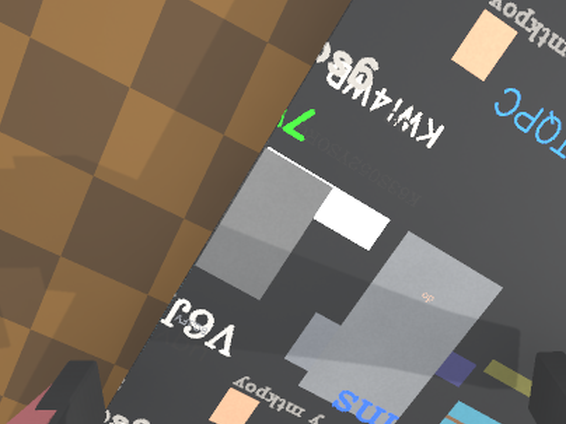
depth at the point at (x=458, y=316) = 12.5 centimeters
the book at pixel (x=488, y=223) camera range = 11.7 centimeters
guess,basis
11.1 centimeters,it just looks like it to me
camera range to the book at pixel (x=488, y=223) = 11.7 centimeters
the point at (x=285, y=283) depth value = 12.5 centimeters
